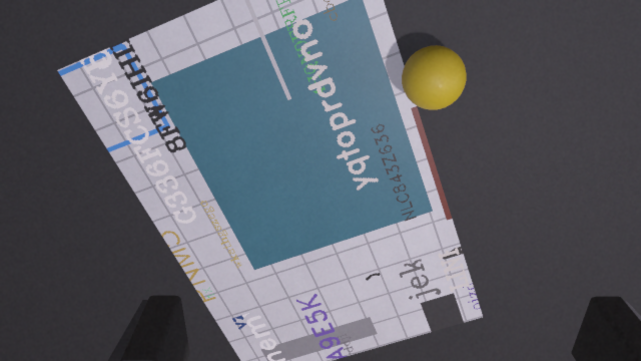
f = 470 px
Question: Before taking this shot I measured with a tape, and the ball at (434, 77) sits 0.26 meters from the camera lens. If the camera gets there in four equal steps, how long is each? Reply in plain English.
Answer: It works out to 0.065 meters.

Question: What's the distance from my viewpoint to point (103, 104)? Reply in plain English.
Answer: 0.304 meters.

